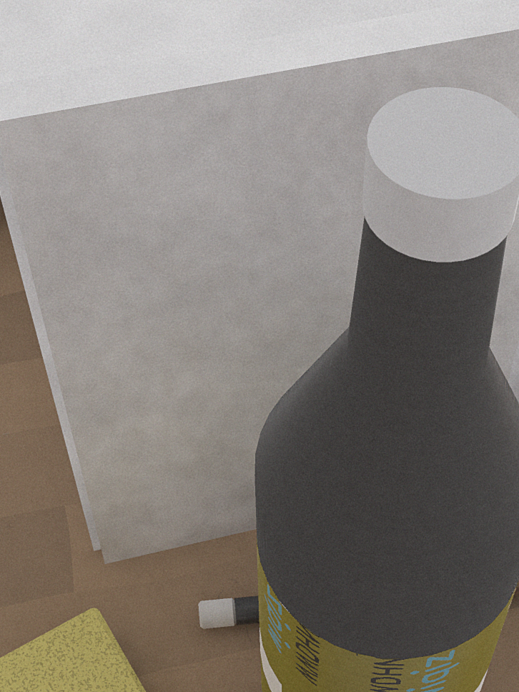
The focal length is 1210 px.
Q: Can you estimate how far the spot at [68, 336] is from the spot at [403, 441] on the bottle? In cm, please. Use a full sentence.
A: The segment joining the spot at [403, 441] on the bottle and the spot at [68, 336] has a length of 14.9cm.
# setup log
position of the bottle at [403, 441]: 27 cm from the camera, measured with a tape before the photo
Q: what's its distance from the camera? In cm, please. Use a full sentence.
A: The z-distance from the camera to the bottle at [403, 441] is 27cm.
